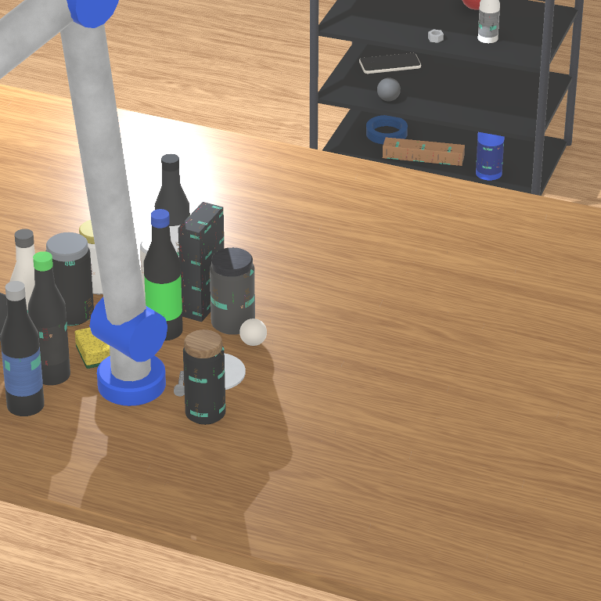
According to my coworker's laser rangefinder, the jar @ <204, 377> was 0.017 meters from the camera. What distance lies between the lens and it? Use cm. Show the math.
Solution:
0.017 meters can't be right, so I'll go by the picture.
Real span ≈ 15.4 cm
Endpoints: (203, 329), (205, 424)
Apparent span = √((205 - 203)² + (424 - 329)²) = 95 px
Focal length ≈ 2210 px
Distance = focal length × real span / apparent span = 2210 × 15.4 / 95 = 358.3 cm
